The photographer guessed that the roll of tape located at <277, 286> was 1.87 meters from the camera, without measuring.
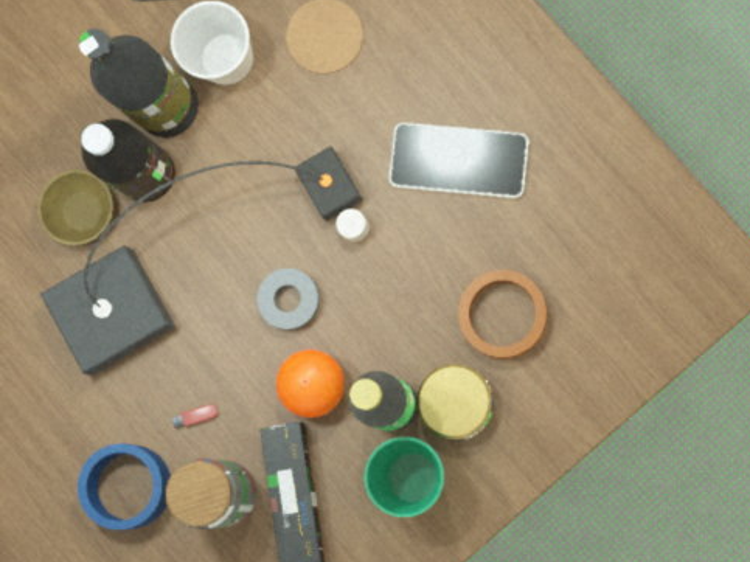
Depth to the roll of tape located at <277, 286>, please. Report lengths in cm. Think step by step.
Real size ≈ 7.0 cm
Opposite edges: (258, 299), (319, 299)
Size in pixels = 319 − 258 = 61 px
Focal length ≈ 1810 px
Distance = focal length × real size / size in pixels = 1810 × 7.0 / 61 = 207.7 cm
